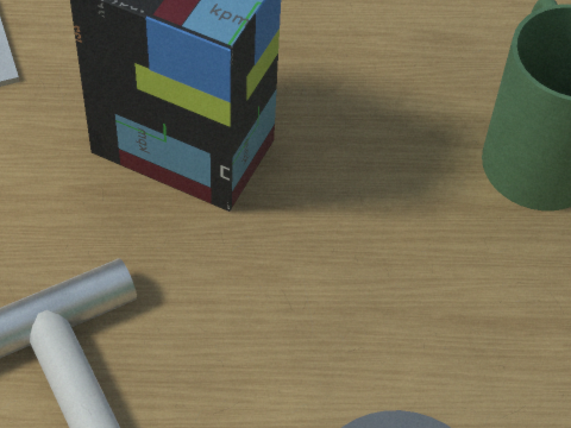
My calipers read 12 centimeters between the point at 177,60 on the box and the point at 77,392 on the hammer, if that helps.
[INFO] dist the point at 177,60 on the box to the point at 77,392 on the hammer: 12 centimeters
